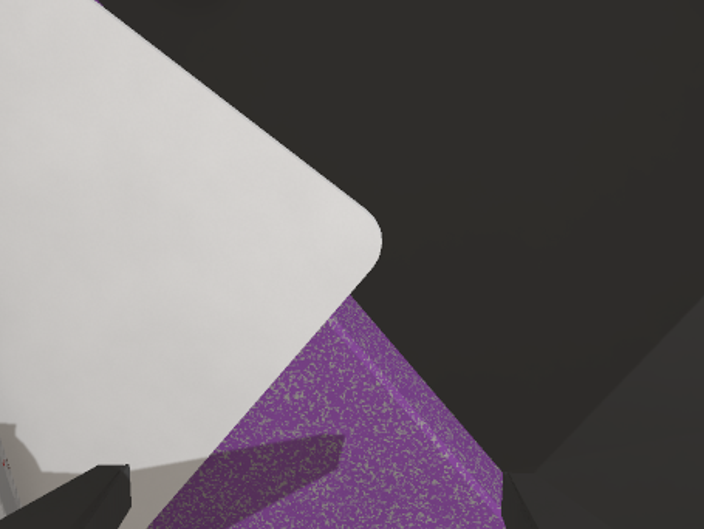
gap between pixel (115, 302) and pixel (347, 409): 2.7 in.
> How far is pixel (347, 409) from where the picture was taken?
7.3 in from the camera.
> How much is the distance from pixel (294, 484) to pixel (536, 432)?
25.6 in
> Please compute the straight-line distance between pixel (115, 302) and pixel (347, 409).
2.7 in
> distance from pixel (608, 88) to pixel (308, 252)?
It comes to 22 in.
